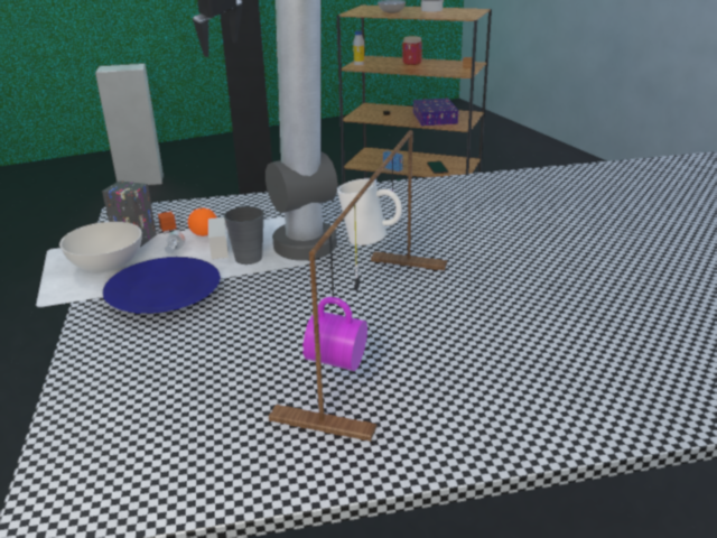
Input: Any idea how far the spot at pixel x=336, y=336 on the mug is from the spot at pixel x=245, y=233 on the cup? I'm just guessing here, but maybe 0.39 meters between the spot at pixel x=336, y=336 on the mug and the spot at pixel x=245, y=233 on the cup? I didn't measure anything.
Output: They're about 0.513 meters apart.
